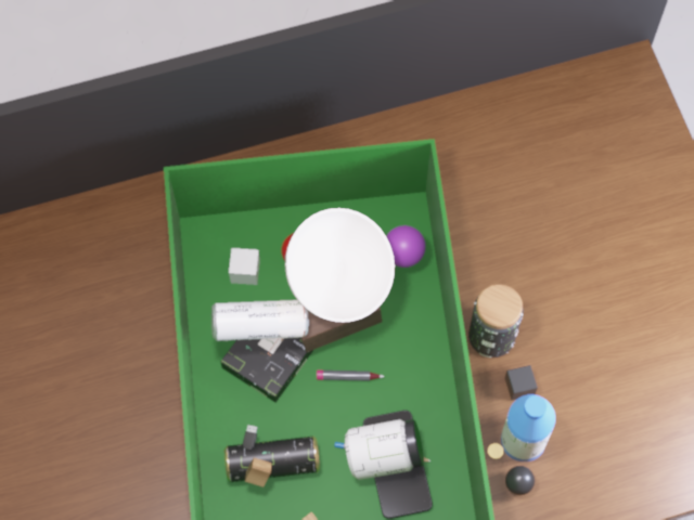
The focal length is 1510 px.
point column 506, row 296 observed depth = 7.1 ft
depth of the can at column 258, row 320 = 7 ft
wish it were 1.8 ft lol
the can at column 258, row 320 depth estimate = 7 ft
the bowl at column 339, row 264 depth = 7.2 ft
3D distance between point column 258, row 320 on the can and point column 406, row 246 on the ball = 0.9 ft
